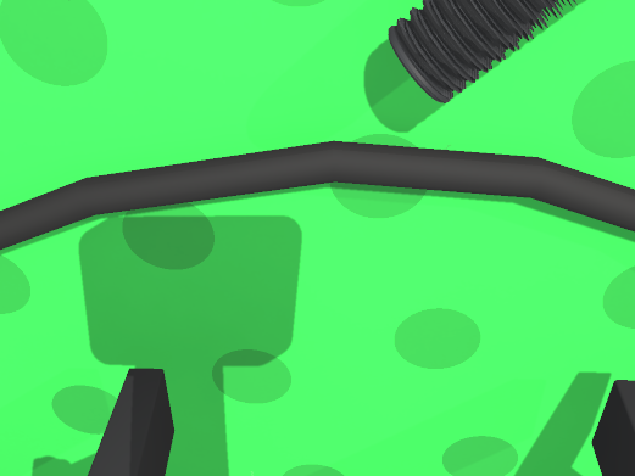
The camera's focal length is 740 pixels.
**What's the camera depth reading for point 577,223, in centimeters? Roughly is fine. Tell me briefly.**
Approximately 11 cm.

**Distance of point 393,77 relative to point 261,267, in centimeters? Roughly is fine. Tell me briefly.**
Roughly 4 cm.

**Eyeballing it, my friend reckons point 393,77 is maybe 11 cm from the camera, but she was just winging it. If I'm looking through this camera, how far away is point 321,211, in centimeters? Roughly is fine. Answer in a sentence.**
It's about 12 cm away.

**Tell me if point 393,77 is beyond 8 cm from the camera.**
Yes.

